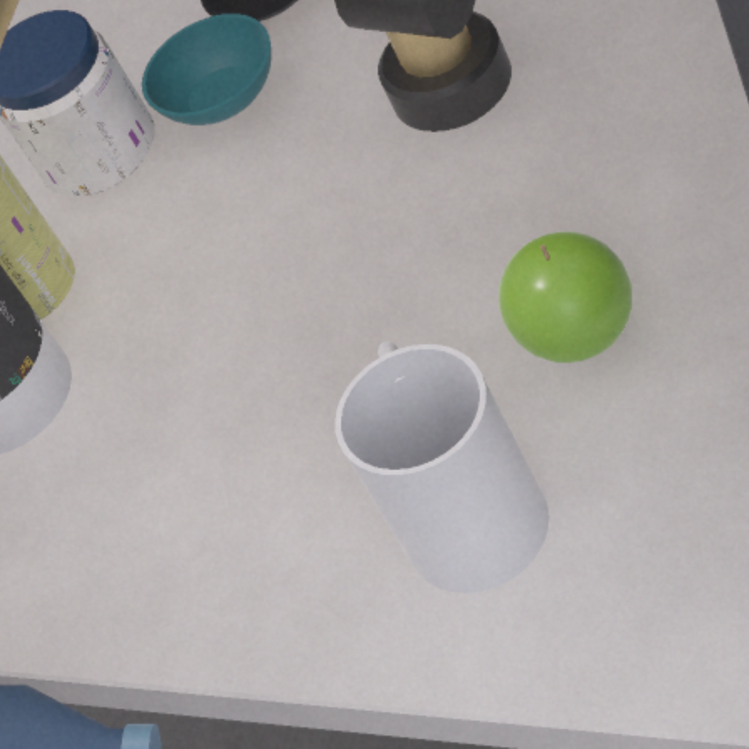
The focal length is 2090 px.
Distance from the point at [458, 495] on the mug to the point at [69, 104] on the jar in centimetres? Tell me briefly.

Approximately 42.4cm.

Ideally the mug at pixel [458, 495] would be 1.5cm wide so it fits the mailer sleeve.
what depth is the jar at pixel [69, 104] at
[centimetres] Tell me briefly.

129.5cm from the camera.

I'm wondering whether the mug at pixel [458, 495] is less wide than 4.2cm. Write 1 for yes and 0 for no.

0

